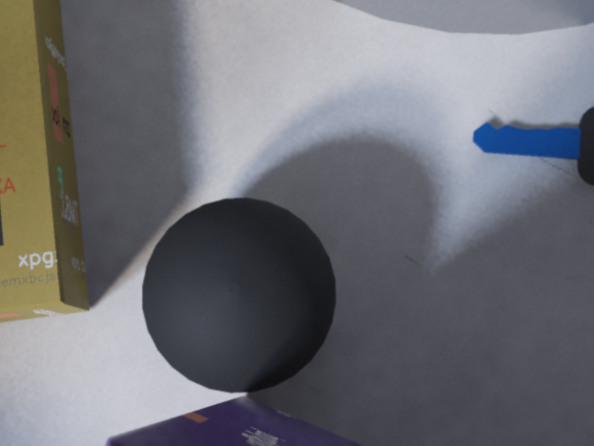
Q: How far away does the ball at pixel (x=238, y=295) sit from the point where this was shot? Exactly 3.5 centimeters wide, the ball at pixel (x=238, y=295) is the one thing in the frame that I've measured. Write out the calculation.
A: Real size ≈ 3.5 cm (your figure)
Edges: (142, 295), (336, 295)
Apparent size = 336 − 142 = 194 px
Focal length ≈ 1280 px
Distance from the camera = focal length × real size / apparent size = 1280 × 3.5 / 194 = 23.1 cm
